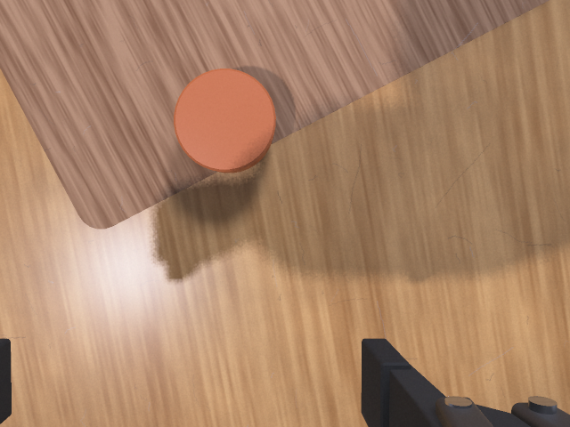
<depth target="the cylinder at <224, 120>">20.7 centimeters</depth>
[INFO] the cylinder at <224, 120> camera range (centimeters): 20.7
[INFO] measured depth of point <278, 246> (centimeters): 24.1
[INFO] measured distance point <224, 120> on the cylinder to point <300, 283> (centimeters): 8.7
